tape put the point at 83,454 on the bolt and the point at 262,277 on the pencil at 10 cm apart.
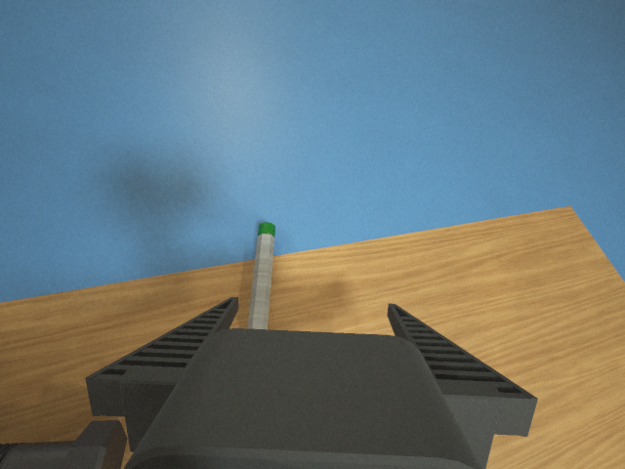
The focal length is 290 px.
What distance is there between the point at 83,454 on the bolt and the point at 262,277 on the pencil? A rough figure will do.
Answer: 10 cm
